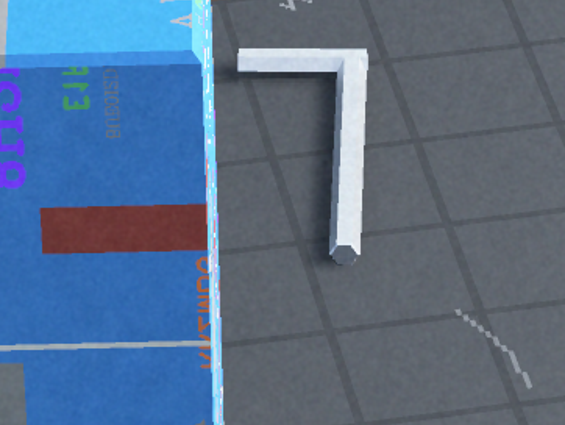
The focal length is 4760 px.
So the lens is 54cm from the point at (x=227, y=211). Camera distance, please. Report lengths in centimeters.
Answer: It's 54cm.
